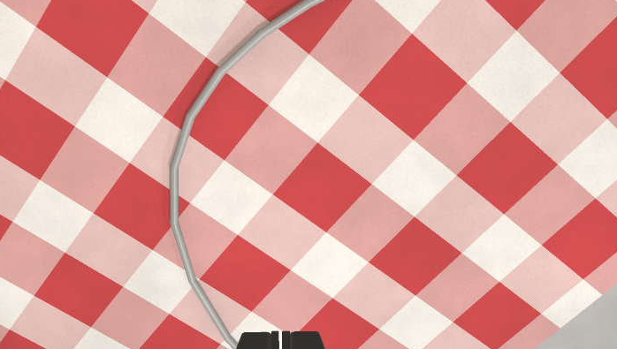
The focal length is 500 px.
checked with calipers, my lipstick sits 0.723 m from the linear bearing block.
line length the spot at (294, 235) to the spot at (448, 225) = 0.071 m
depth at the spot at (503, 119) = 0.213 m
